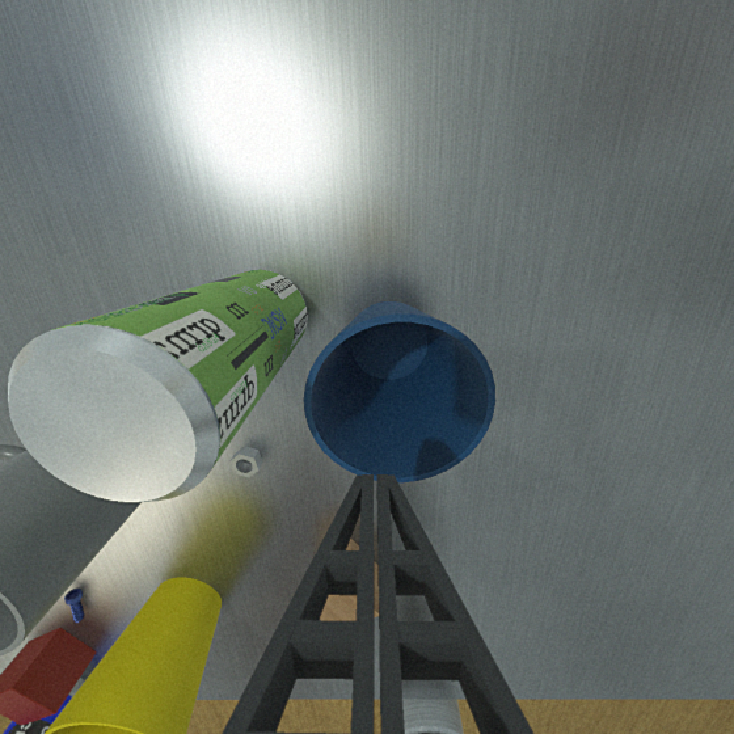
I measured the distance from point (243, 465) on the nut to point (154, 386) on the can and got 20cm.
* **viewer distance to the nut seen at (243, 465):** 25.8cm.
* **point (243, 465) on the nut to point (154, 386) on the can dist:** 20cm.
